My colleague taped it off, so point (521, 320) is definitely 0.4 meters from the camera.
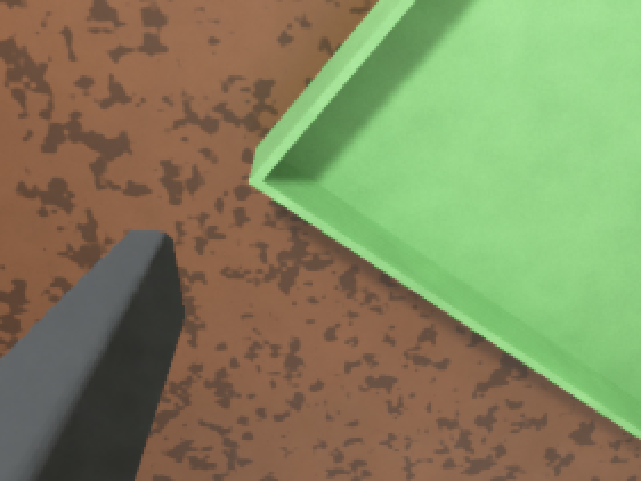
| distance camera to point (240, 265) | 0.39 meters |
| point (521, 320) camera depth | 0.4 meters |
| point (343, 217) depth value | 0.36 meters |
